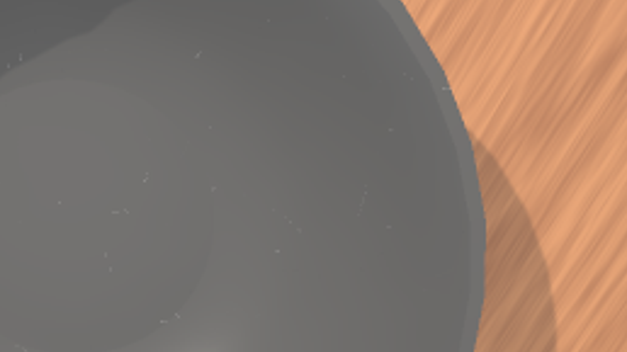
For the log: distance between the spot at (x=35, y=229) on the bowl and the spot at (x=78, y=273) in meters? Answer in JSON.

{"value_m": 0.015}

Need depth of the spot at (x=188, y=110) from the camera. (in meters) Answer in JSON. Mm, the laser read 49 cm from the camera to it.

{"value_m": 0.49}

